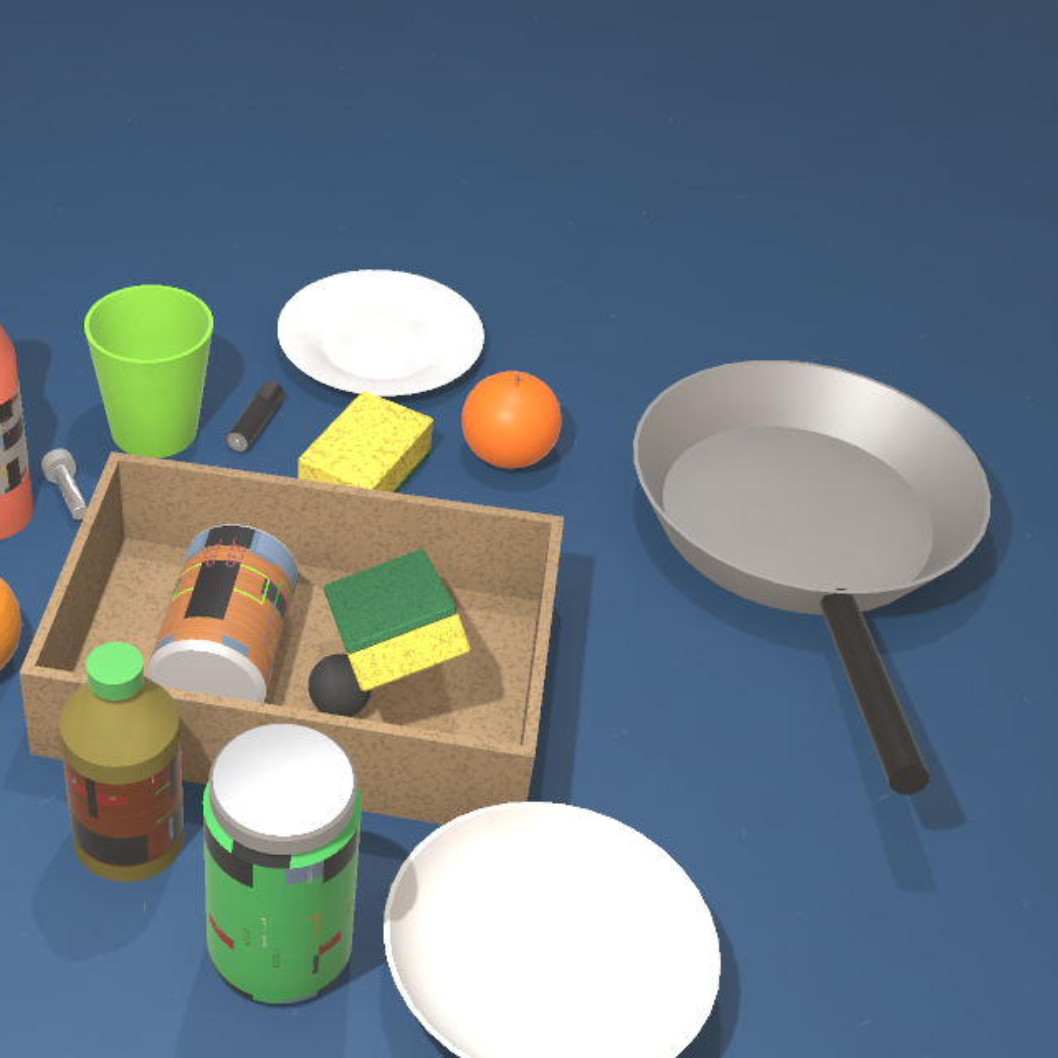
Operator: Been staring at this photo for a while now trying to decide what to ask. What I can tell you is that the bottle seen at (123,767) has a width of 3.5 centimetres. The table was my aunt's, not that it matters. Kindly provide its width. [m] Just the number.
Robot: 0.035
